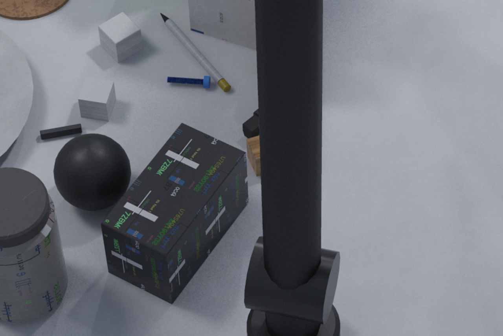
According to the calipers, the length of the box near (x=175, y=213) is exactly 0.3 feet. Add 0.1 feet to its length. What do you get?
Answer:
That would be 0.4 feet.
